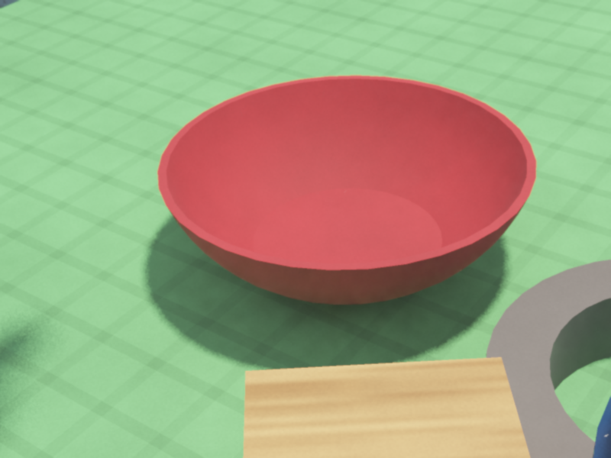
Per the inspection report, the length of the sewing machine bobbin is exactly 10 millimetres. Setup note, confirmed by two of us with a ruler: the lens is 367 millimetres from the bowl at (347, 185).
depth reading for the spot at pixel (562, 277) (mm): 287
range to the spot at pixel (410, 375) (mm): 218
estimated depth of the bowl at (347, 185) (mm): 367
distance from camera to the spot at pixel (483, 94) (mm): 432
